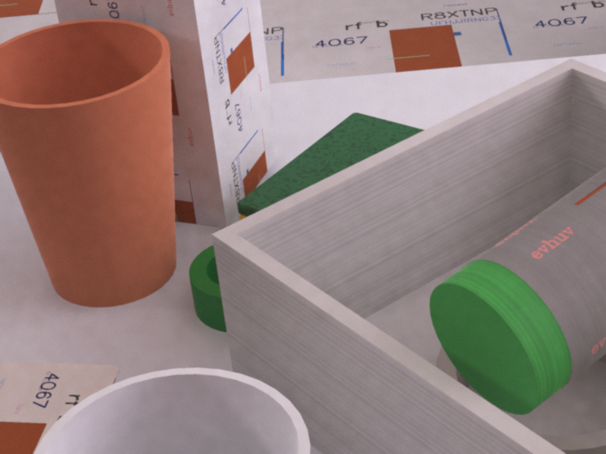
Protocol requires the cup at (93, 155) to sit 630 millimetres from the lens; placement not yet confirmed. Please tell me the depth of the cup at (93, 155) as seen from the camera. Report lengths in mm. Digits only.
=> 565
